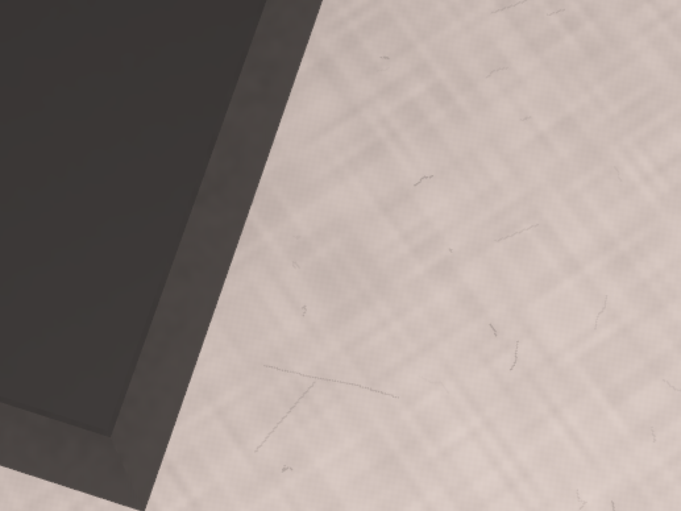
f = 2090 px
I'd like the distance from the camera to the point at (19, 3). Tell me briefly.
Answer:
0.355 m, roughly.
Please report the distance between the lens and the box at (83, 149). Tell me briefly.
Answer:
0.347 m from the camera.
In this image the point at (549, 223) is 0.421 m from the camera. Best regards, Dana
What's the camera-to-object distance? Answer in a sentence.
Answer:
That's given as 0.421 m.
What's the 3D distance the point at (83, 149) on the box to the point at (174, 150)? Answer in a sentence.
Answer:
I get 0.015 m.
